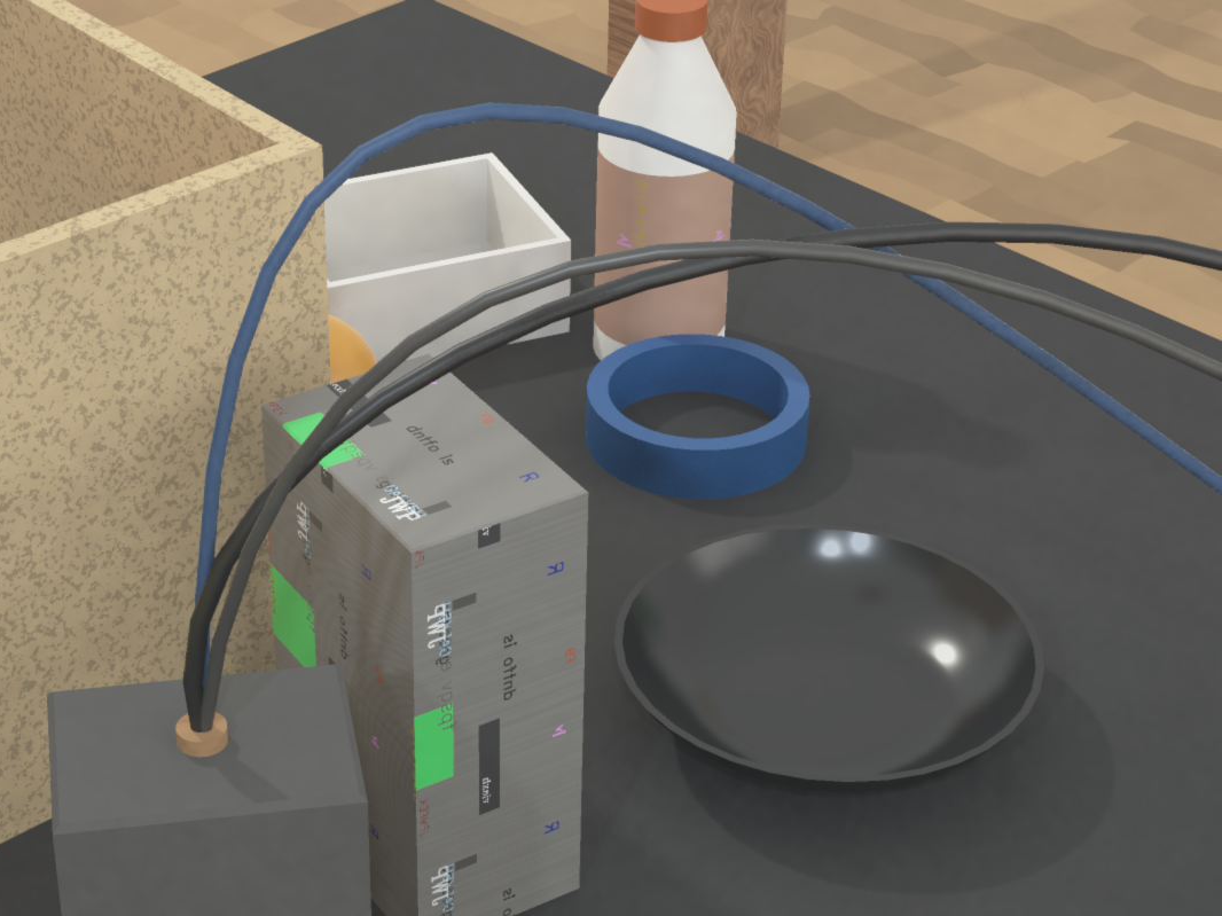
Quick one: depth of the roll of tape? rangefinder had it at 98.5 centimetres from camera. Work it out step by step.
Depth = 98.5 cm (from the question)
No estimate is needed, so the answer is 98.5 cm.
